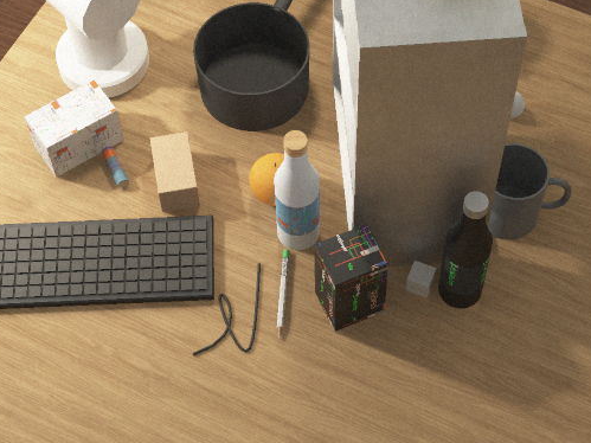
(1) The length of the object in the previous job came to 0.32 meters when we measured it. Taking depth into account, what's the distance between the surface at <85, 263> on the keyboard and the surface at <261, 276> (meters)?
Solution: The vector from the surface at <85, 263> on the keyboard to the surface at <261, 276> has a length of 0.24 meters.
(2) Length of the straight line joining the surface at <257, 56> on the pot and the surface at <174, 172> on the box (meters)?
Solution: Going straight from the surface at <257, 56> on the pot to the surface at <174, 172> on the box covers 0.27 meters.
